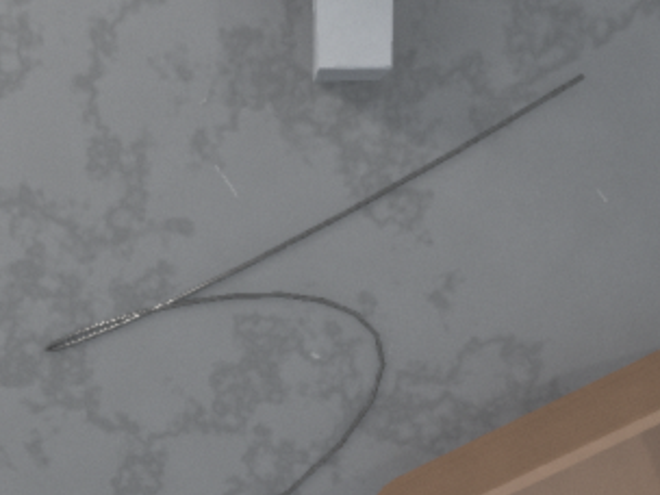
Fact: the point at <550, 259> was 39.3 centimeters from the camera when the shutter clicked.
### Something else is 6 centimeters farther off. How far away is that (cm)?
45.3 centimeters

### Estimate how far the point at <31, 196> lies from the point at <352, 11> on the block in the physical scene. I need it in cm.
20.2 centimeters

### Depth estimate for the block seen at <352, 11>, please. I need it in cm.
32.7 centimeters

